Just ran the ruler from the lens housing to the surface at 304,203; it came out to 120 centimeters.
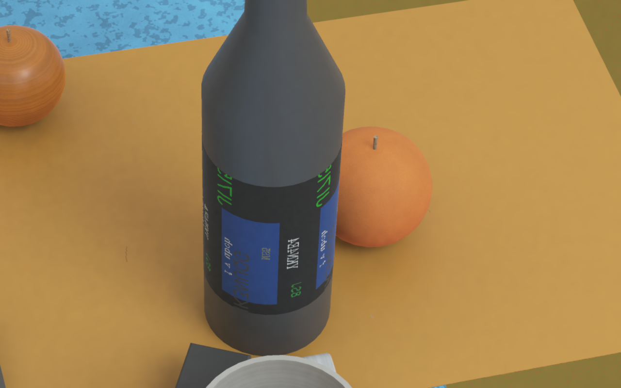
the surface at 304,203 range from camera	120 centimeters
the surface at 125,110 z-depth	147.2 centimeters
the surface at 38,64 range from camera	141 centimeters
